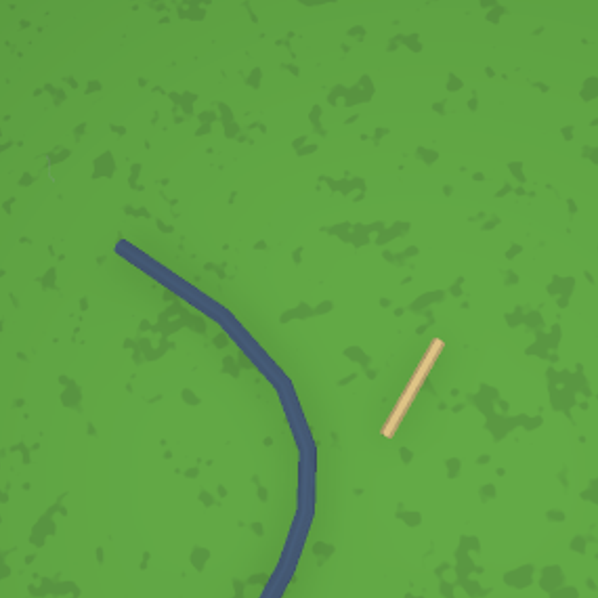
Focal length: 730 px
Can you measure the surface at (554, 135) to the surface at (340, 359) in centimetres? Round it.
~10cm.
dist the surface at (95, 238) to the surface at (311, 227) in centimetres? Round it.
~8cm.
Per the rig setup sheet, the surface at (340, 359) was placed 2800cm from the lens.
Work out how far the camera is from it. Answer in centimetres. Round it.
Roughly 23cm. The 2800cm figure must have the wrong number or unit.
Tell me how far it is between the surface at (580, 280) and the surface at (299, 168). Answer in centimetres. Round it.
~10cm.
